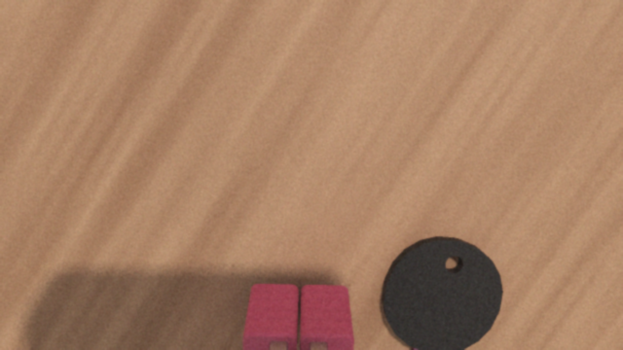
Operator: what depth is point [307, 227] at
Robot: 0.114 m
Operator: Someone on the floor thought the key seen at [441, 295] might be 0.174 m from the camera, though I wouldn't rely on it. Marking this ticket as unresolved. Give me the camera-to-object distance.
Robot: 0.115 m
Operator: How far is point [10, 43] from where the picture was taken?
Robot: 0.104 m
